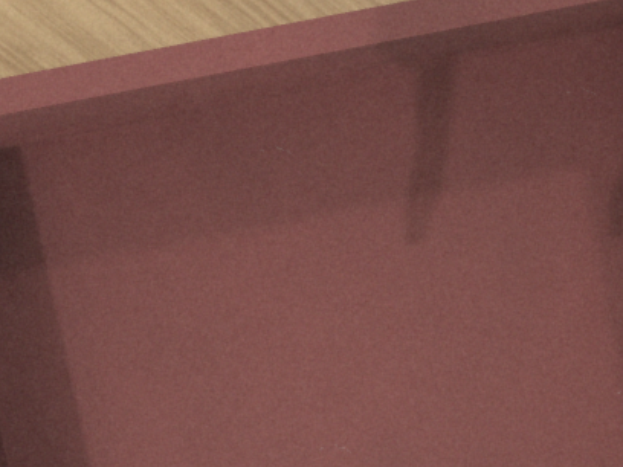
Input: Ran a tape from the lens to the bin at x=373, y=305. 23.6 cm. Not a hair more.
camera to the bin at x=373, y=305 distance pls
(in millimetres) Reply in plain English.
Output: It's 236 millimetres away.
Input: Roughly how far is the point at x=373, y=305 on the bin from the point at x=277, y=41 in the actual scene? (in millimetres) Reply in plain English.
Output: Straight line: 96 millimetres.
